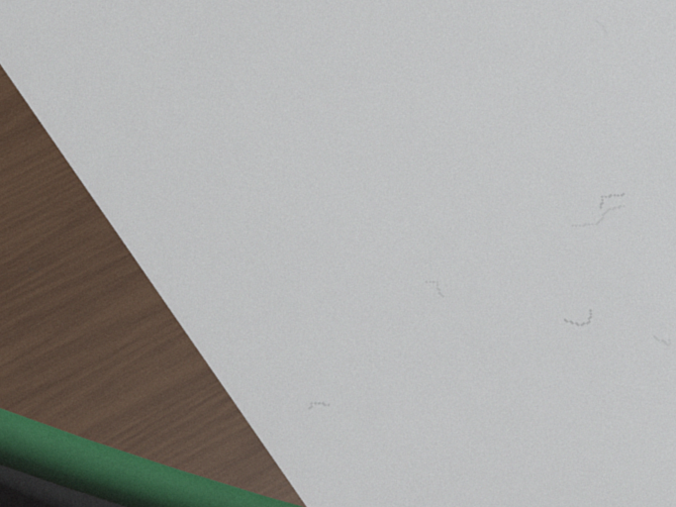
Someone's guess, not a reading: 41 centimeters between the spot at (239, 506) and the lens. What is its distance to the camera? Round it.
~42 centimeters
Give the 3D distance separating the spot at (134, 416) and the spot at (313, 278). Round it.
~6 centimeters
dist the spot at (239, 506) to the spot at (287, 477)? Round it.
~23 centimeters
